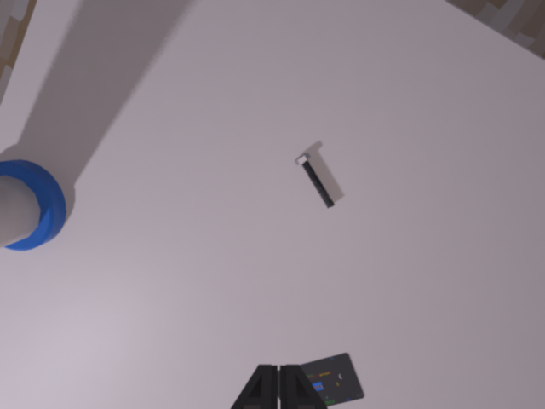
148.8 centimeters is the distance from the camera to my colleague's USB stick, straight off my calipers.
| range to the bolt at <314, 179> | 32.9 centimeters |
